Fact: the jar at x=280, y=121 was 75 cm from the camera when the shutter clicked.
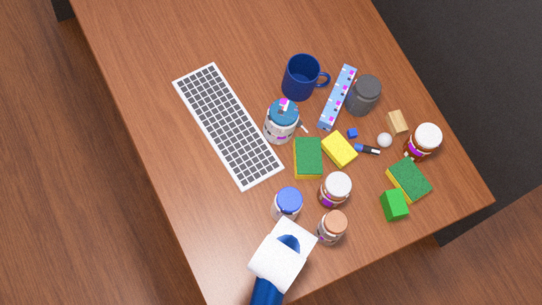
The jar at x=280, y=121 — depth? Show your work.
Distance ≈ 75.0 cm (given)
No estimate is needed, so the answer is 75.0 cm.
